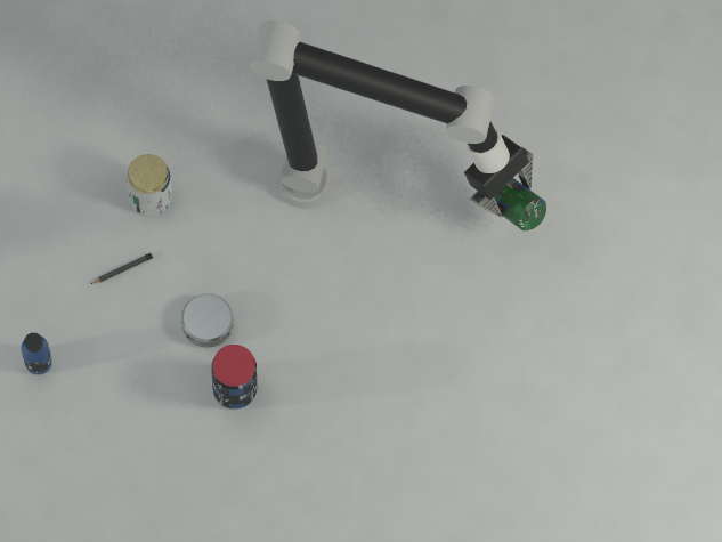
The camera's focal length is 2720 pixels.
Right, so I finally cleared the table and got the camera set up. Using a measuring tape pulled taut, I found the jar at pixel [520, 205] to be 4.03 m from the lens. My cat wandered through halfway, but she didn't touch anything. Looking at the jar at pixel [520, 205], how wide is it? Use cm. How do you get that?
Depth = 403.0 cm, as given
Endpoints: (509, 220), (531, 191)
Apparent size = sqrt((531 - 509)^2 + (220 - 191)^2) = 36 px
True size = depth * apparent size / focal length = 403.0 * 36 / 2720 = 5.3 cm
